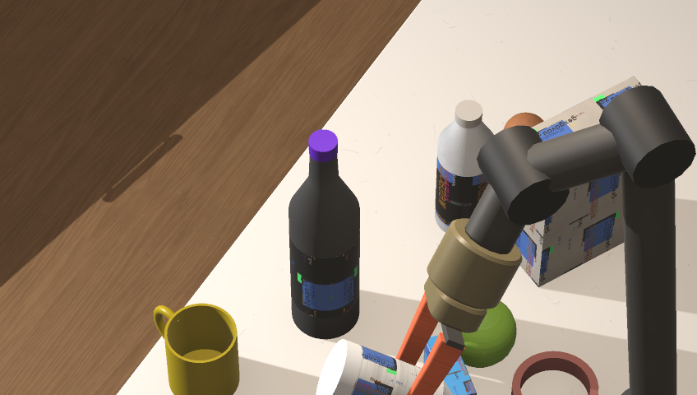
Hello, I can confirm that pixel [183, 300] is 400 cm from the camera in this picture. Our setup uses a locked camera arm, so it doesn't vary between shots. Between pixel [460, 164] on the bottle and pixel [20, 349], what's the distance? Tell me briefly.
Straight line: 125 cm.
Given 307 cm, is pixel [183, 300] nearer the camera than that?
nope
